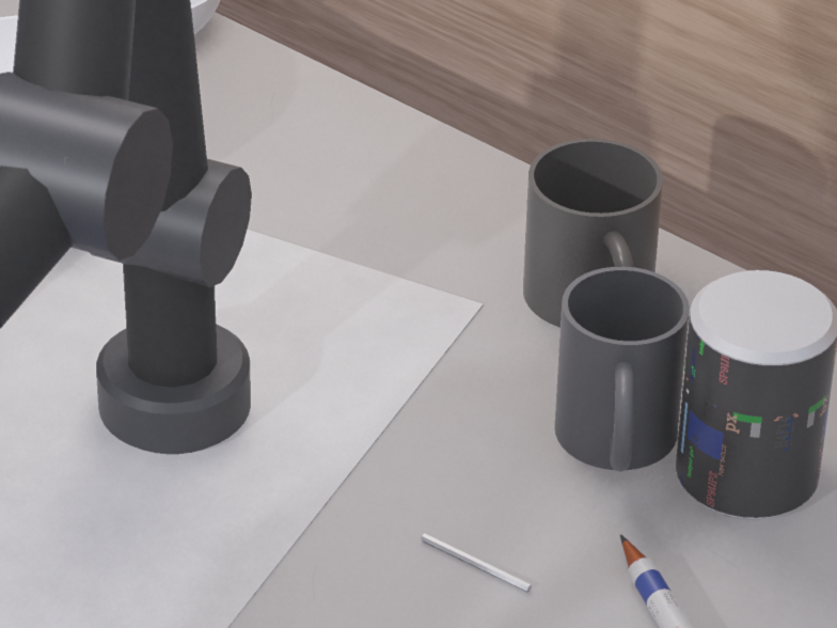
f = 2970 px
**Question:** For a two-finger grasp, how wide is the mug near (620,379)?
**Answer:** 0.06 metres

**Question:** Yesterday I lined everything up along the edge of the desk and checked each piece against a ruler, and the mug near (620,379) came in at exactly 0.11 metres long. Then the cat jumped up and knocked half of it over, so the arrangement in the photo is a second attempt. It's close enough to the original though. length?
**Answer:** 0.11 metres

